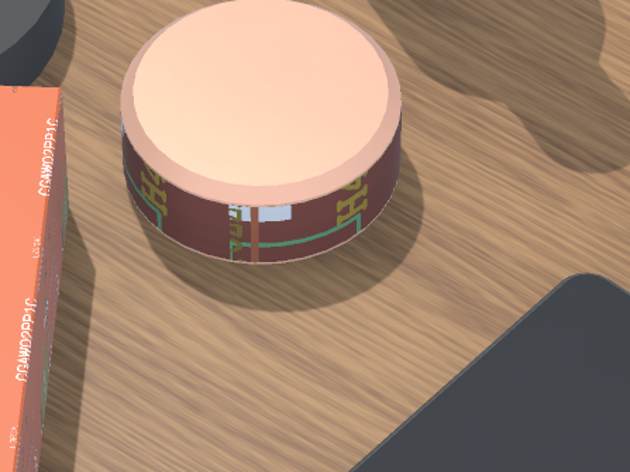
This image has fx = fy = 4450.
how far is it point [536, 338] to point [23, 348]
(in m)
0.16
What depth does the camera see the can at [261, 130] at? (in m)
1.33
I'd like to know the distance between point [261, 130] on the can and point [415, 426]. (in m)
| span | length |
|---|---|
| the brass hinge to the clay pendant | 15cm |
0.11
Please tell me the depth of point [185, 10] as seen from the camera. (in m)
1.41
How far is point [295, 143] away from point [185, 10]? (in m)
0.1
